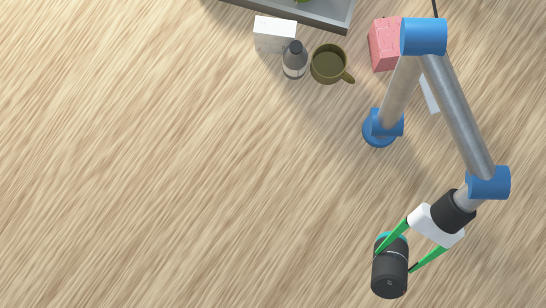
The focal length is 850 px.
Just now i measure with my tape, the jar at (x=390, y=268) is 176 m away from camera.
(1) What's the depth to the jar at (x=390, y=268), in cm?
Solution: 176 m can't be right. It looks like about 176 centimetres.
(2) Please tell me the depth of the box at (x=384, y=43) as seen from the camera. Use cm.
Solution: 198 centimetres.
